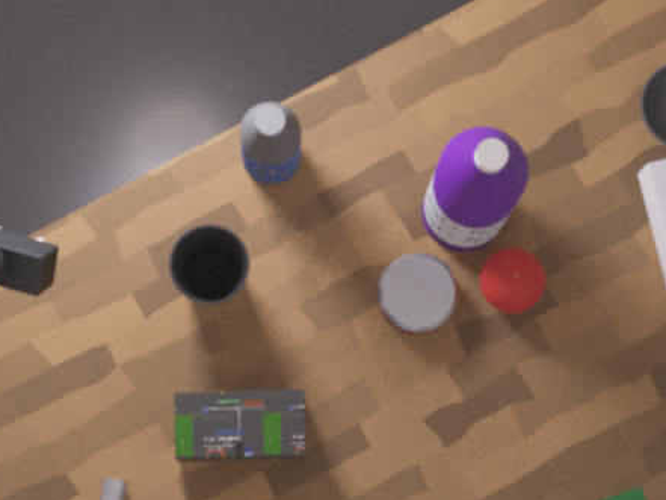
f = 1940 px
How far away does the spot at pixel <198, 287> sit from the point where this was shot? Around 2.1 m.
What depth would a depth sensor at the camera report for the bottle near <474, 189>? Estimated at 1.86 m.
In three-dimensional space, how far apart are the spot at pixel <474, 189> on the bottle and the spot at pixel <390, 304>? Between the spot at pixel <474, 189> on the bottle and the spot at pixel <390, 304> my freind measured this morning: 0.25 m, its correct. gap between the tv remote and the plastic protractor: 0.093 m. Straight line: 0.25 m.
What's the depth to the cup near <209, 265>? It's 2.09 m away.
